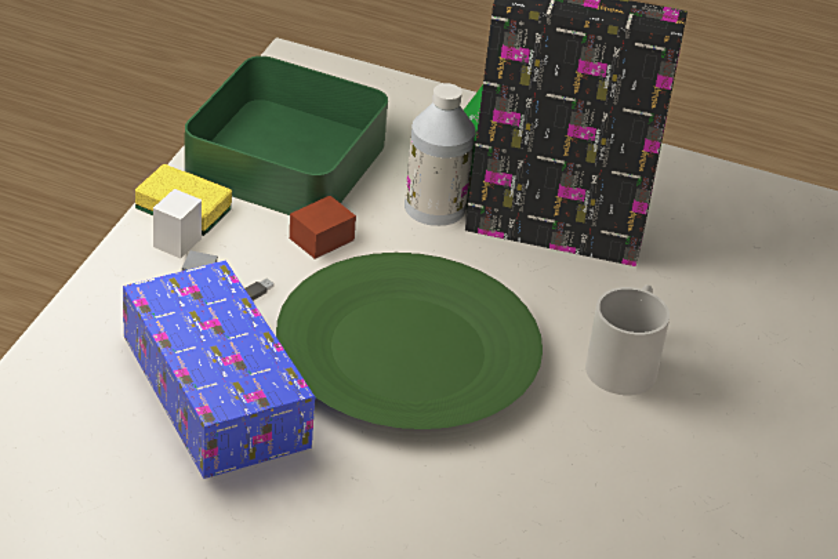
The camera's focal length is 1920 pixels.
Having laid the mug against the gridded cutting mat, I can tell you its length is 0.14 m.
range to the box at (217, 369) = 2.36 m
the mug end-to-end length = 0.14 m
